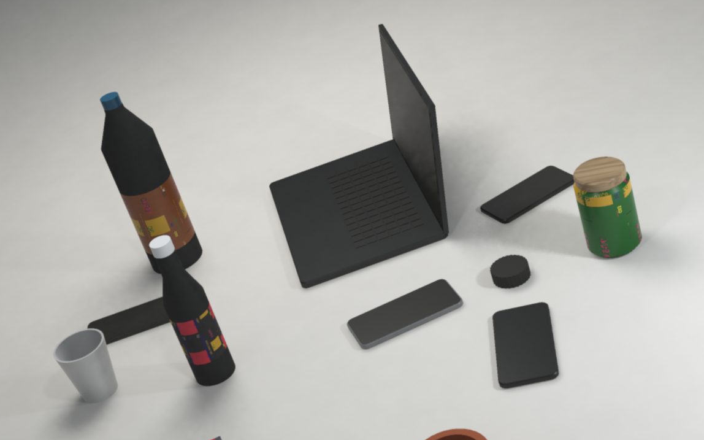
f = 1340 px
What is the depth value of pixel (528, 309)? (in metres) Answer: 1.83
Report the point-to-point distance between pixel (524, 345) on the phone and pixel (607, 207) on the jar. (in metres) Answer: 0.23
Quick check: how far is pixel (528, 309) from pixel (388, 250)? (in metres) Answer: 0.3
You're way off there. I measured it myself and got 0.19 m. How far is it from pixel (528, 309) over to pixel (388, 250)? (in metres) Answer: 0.19
